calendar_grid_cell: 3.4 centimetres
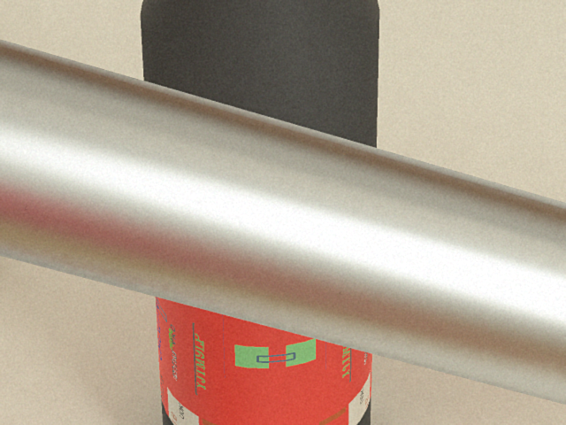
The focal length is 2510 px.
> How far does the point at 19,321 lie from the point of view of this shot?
around 113.7 centimetres
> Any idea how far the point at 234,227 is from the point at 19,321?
around 57.2 centimetres
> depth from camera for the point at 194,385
around 100.2 centimetres
